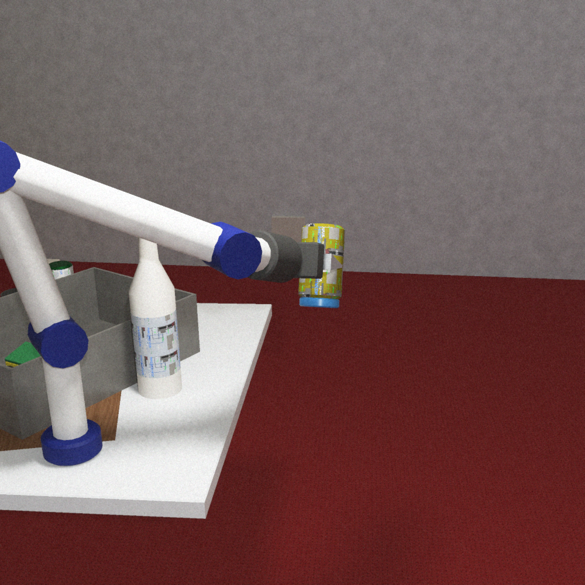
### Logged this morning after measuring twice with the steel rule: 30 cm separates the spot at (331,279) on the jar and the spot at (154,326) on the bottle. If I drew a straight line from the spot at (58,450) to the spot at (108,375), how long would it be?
22 cm.

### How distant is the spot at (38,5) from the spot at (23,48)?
26.2 cm.

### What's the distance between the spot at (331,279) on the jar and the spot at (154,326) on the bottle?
30 cm.

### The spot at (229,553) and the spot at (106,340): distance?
110.1 cm.

